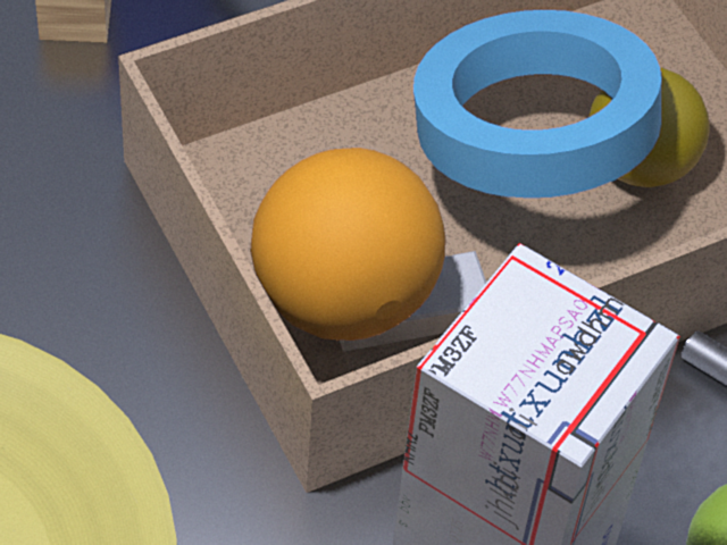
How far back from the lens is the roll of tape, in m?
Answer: The depth of the roll of tape is 0.939 metres.
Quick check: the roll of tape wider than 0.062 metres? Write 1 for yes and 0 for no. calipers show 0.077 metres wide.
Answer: 1
